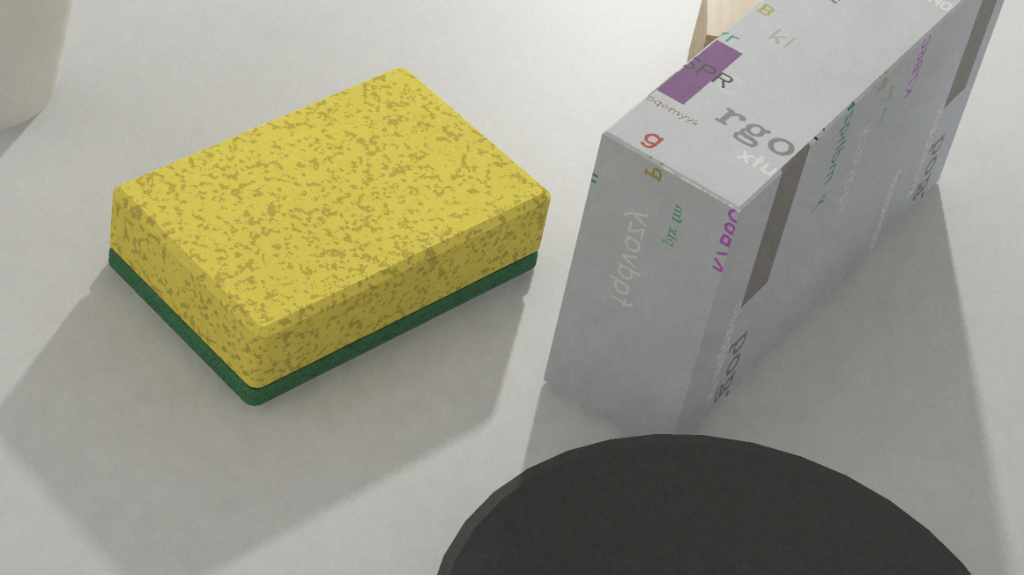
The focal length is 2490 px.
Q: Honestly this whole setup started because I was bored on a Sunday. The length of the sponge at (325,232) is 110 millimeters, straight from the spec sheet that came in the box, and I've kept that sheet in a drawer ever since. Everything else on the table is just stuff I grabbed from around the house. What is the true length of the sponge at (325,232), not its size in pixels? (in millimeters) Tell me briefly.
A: Using the given value, 110 millimeters.
